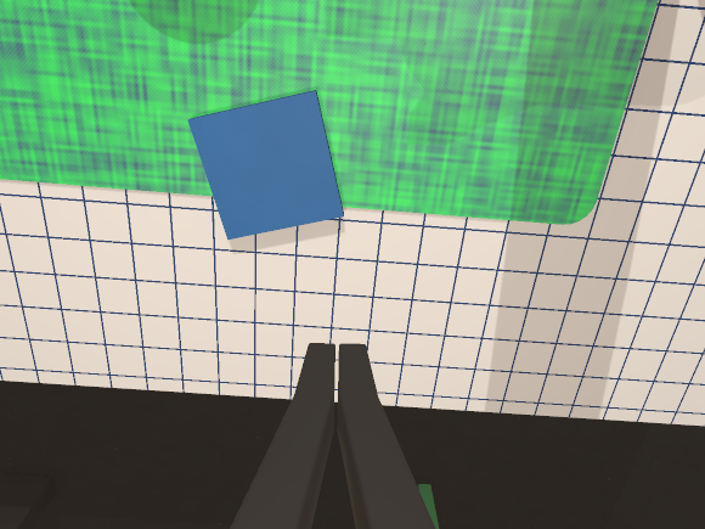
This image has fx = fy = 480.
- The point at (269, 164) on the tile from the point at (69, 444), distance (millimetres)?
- ~1385 mm.
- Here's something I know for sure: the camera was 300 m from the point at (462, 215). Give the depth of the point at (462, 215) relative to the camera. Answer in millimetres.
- Roughly 303 mm. The 300 m figure must have the wrong number or unit.
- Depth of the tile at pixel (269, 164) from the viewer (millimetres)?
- ~280 mm.
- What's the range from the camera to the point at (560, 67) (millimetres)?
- ~268 mm.
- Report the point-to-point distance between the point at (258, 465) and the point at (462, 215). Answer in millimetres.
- ~1253 mm.
